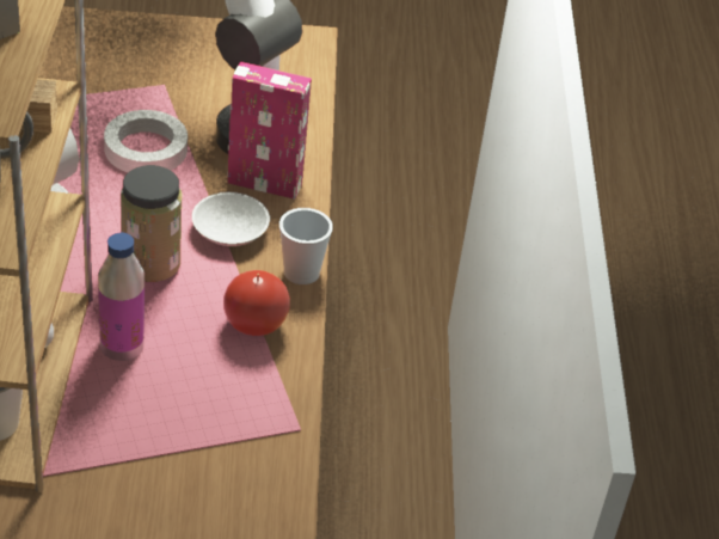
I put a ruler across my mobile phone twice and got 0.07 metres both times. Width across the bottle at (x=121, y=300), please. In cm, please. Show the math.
Distance ≈ 186.2 cm
Endpoints: (99, 296), (143, 296)
Apparent span = 143 − 99 = 44 px
Focal length ≈ 1620 px
Actual span = distance × apparent span ÷ focal length = 186.2 × 44 ÷ 1620 = 5.1 cm
